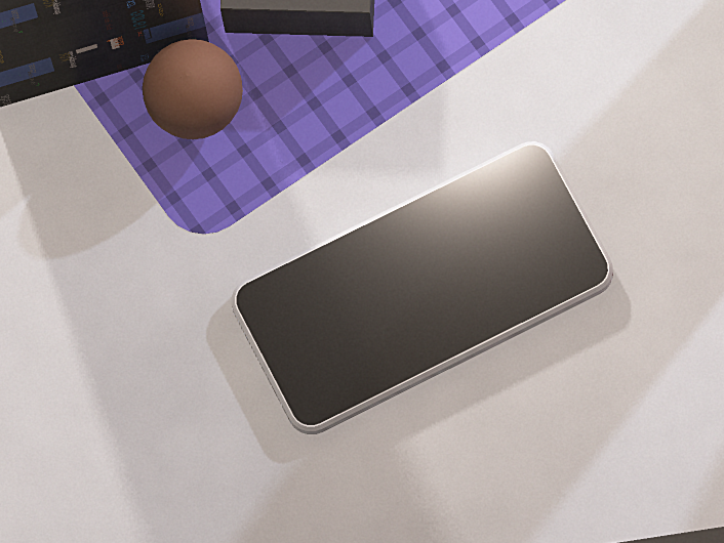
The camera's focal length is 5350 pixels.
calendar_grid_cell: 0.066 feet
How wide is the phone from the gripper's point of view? about 0.2 feet
